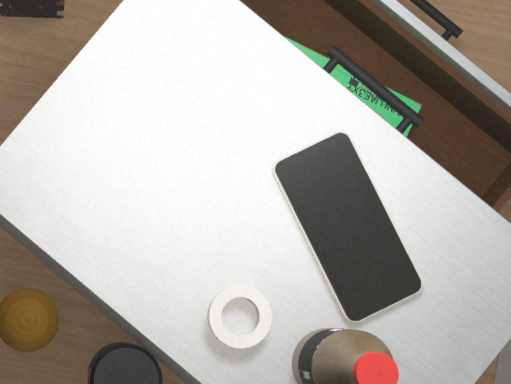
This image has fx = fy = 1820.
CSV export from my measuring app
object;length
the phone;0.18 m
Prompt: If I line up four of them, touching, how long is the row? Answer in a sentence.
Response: That would be 0.72 m.

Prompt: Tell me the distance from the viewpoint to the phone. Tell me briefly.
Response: Depth: 1.81 m.

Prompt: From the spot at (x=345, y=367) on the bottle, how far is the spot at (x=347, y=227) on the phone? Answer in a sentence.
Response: I get 0.25 m.

